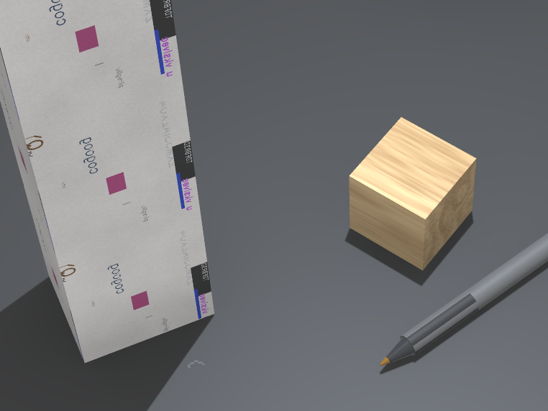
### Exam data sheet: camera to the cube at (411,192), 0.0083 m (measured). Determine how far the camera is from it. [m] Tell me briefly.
Roughly 0.556 m. The 0.0083 m figure must have the wrong number or unit.

